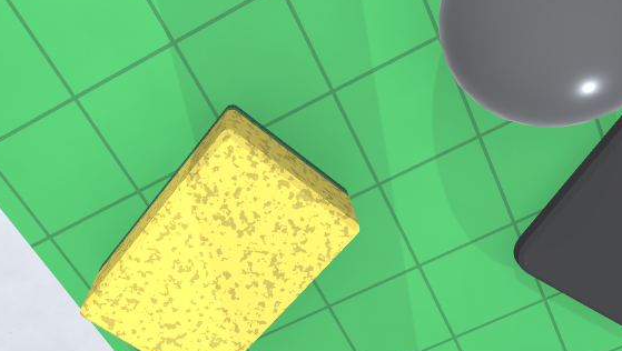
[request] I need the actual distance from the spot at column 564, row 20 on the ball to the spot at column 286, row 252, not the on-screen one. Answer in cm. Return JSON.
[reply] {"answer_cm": 10.9}
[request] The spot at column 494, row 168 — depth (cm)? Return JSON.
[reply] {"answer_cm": 23.3}
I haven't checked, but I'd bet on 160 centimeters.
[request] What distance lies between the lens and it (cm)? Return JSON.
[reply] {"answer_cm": 23.3}
